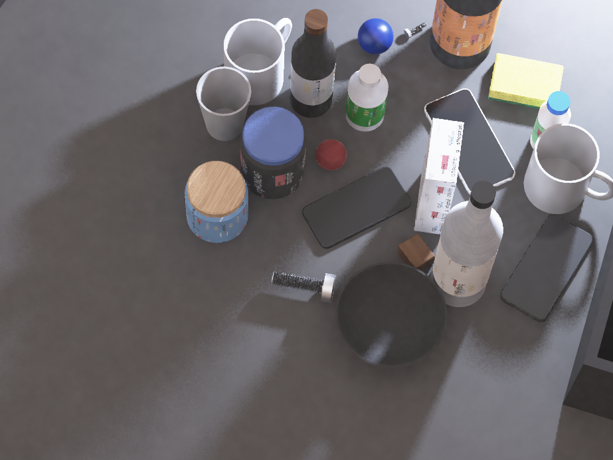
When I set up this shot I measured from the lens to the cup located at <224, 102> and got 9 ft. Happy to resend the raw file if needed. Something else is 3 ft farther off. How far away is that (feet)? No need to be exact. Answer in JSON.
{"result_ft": 12}

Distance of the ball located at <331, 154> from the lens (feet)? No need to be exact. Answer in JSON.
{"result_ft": 9}

